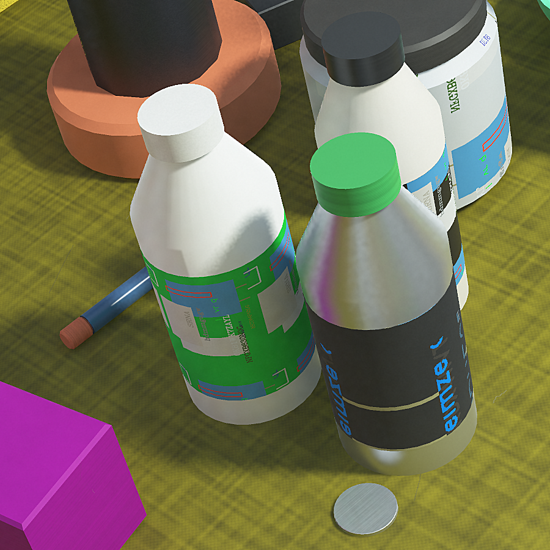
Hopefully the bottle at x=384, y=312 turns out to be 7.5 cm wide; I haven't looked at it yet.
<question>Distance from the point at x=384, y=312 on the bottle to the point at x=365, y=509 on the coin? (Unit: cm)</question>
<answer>about 9.2 cm</answer>
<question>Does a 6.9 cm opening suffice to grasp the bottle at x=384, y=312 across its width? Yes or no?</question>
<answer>yes</answer>
